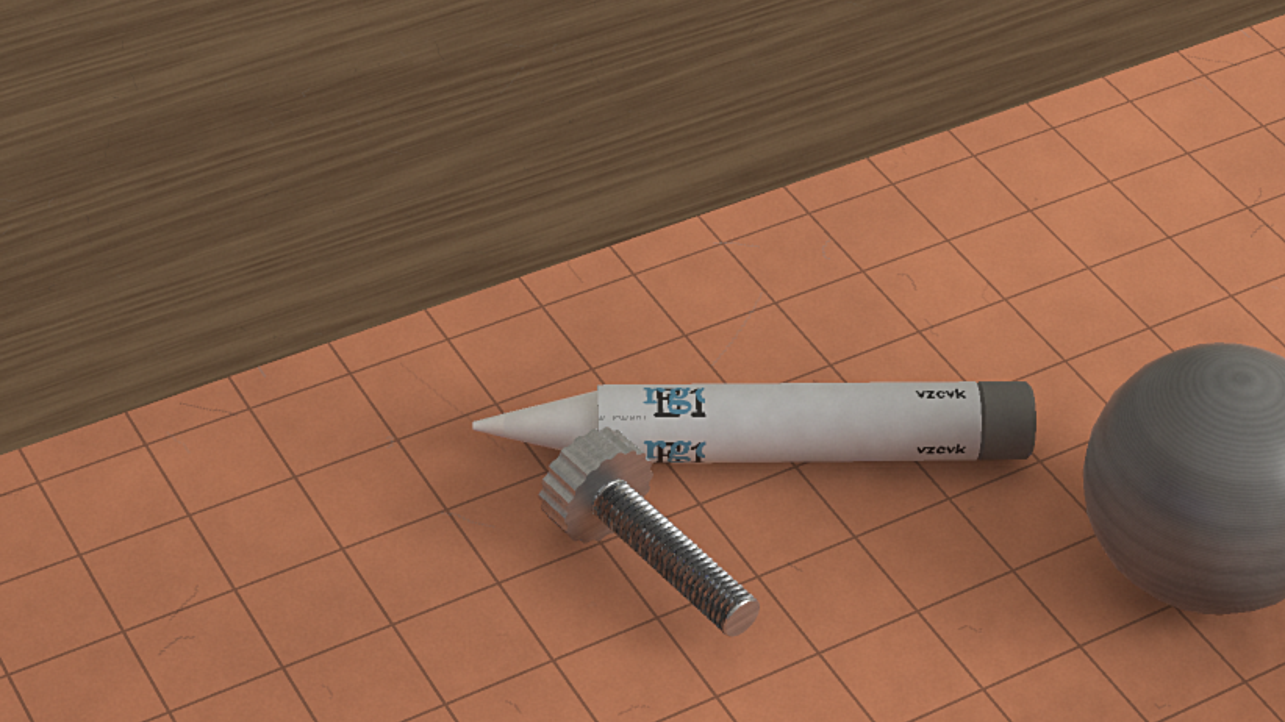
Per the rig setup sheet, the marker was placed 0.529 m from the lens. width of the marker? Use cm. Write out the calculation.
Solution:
Distance from the camera ≈ 52.9 cm, as given
Endpoints: (753, 383), (754, 461)
Apparent size = √((754 − 753)² + (461 − 383)²) = 78 px
Focal length ≈ 2670 px
Actual size = distance from the camera × apparent size / focal length = 52.9 × 78 / 2670 = 1.5 cm
